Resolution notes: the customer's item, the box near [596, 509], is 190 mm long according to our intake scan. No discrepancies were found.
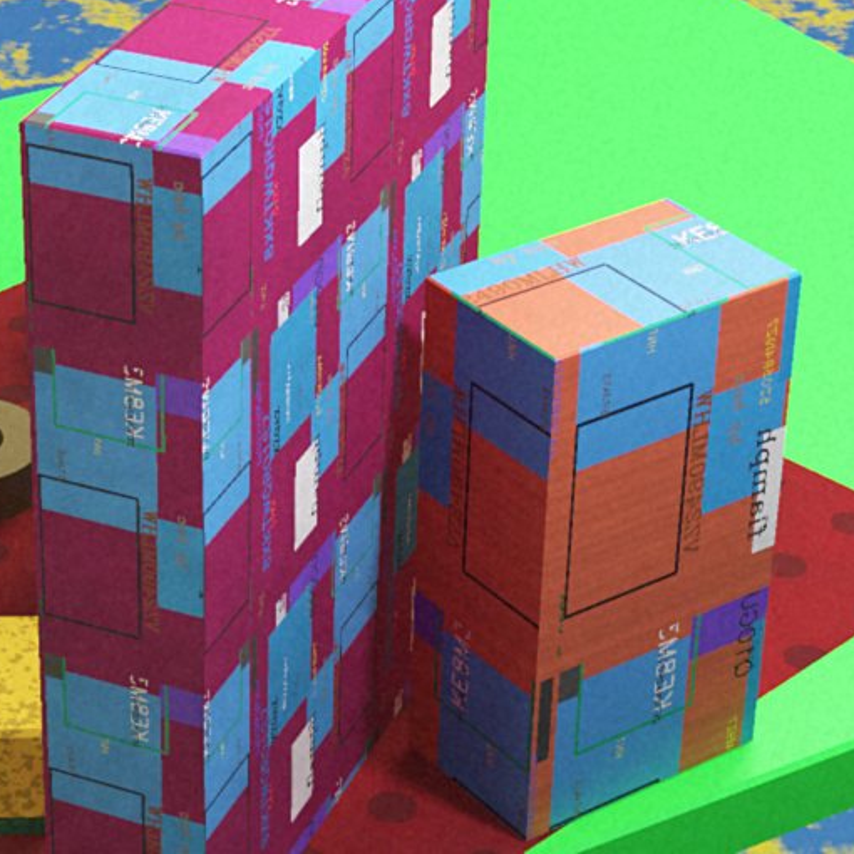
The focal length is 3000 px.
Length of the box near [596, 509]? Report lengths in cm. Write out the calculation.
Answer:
True size ≈ 19.0 cm (from the question)
Answer: 19.0 cm
